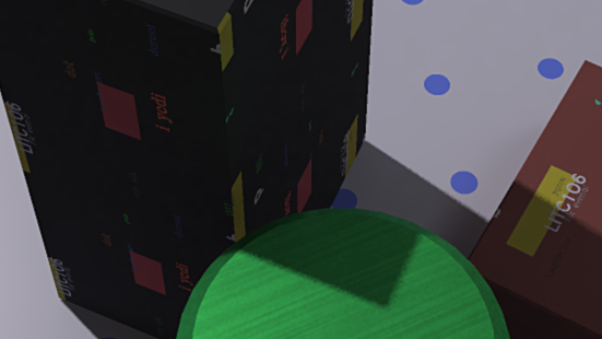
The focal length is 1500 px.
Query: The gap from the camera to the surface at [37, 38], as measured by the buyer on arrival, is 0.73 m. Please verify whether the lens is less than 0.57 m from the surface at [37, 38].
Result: no
